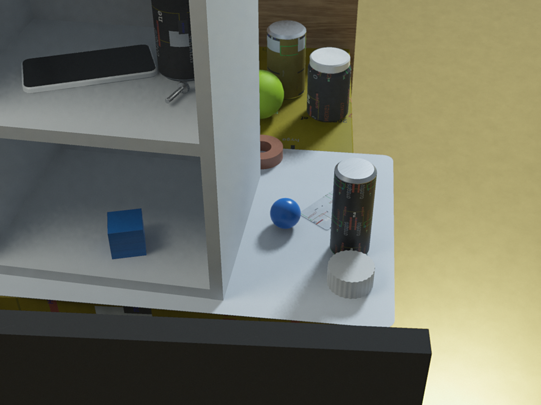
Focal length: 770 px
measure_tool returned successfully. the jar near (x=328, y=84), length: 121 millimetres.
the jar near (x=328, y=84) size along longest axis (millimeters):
121
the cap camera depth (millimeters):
964
